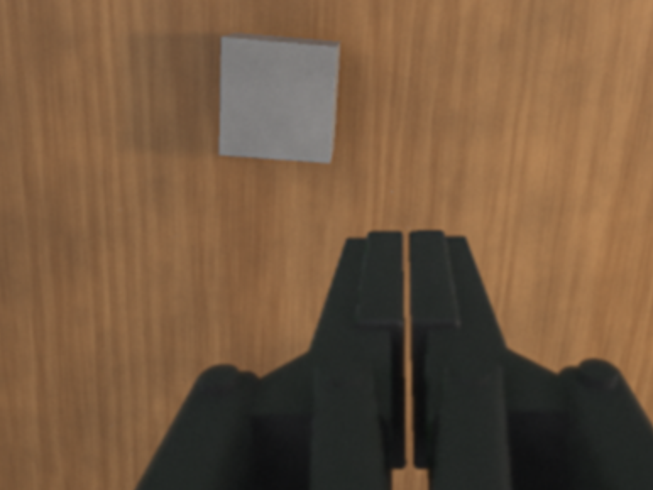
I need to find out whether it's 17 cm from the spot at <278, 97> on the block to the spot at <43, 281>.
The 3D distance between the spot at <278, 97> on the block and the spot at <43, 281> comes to 18.9 cm.
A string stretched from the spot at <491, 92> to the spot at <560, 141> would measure 4.9 cm.
